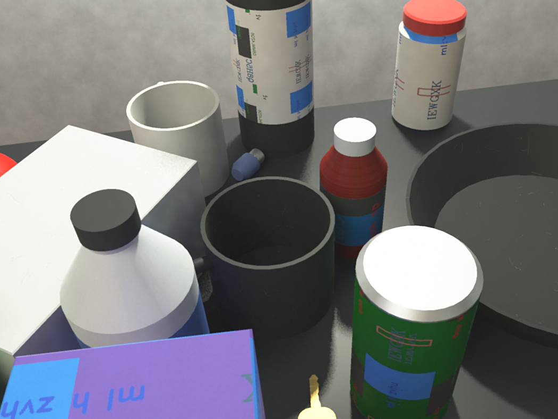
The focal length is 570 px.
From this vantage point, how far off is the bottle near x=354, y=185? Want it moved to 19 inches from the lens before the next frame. Roughly 16.3 inches.
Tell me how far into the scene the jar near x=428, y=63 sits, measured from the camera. Roughly 20.9 inches from the viewpoint.
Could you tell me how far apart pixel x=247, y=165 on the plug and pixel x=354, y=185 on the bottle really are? Straight line: 5.8 inches.
